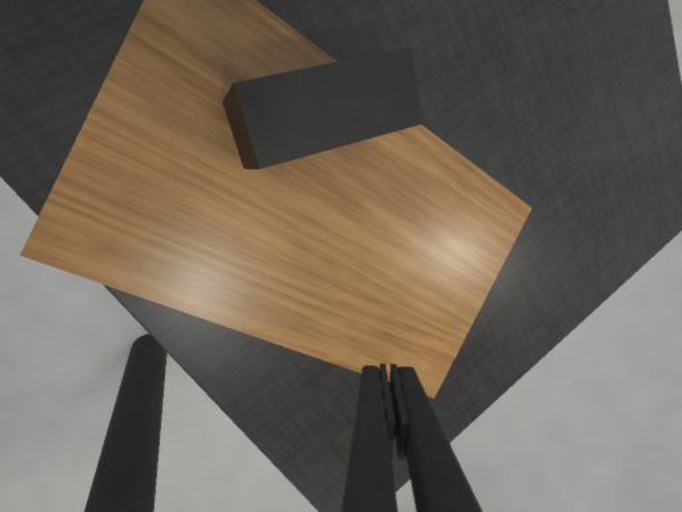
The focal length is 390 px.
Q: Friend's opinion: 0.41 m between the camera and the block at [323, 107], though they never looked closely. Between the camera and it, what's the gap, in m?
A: 0.221 m.
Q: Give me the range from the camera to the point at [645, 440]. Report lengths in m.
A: 2.11 m.
